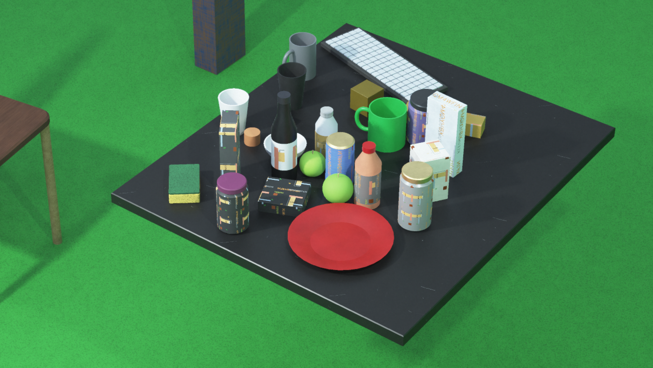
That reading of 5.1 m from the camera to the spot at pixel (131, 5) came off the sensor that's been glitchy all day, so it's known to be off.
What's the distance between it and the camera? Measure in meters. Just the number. 5.85
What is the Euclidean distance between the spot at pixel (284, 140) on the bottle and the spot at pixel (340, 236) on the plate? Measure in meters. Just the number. 0.26
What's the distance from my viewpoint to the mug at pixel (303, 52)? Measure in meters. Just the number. 4
